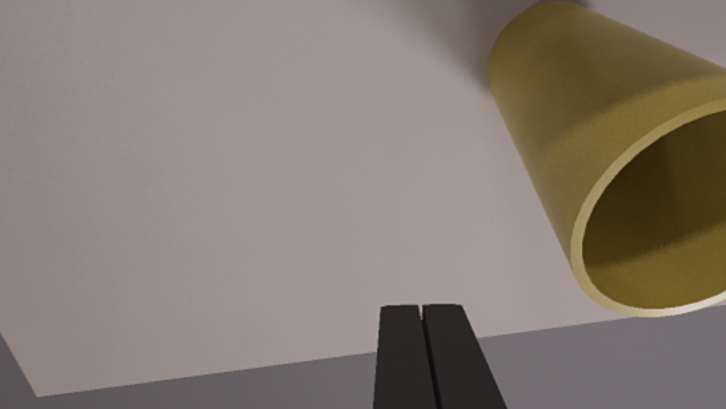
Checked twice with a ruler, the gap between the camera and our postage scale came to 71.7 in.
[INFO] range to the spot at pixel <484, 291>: 11.7 in
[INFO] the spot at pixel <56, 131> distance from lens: 8.7 in
